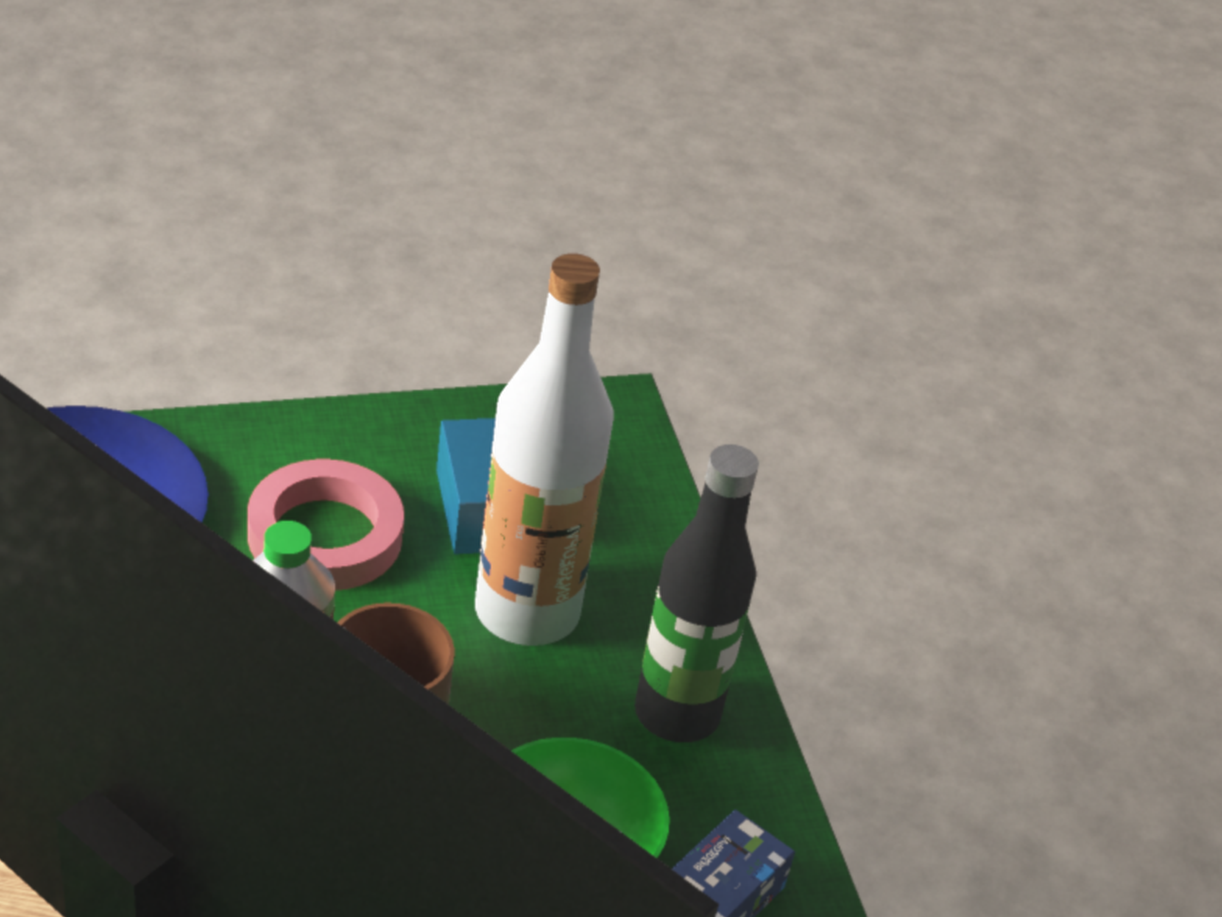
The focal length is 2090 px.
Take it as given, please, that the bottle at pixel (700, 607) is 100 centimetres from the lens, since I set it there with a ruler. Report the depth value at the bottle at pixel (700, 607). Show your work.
Depth: about 100.0 cm (your figure)
There's nothing to calculate: the depth is 100.0 cm.
